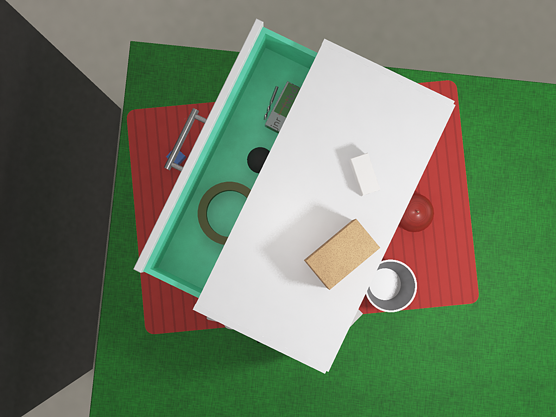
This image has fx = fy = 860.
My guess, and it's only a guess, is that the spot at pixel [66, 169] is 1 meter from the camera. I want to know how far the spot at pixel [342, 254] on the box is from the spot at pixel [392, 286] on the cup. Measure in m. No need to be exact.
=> 0.4 meters
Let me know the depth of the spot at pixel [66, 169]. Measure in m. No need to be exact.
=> 1.9 meters
